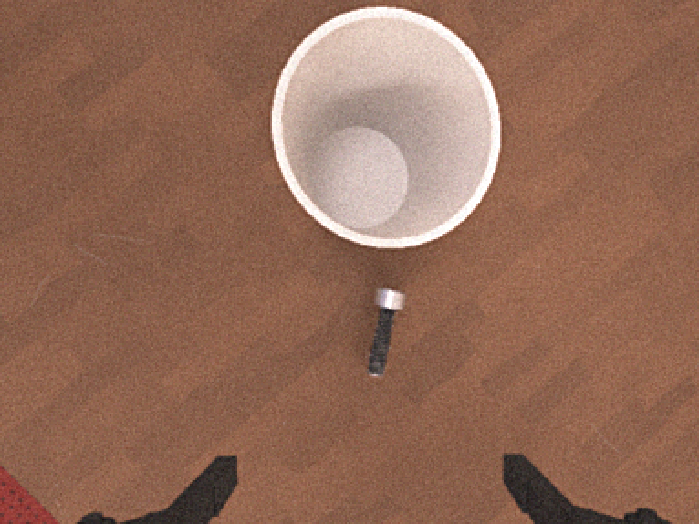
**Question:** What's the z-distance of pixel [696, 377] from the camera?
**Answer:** 0.279 m

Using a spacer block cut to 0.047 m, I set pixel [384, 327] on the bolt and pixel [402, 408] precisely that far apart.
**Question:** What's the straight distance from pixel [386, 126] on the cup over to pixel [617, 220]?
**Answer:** 0.139 m

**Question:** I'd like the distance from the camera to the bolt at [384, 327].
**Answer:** 0.248 m

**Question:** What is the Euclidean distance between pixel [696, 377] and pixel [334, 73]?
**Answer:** 0.26 m

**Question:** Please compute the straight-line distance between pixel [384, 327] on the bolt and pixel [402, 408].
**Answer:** 0.047 m

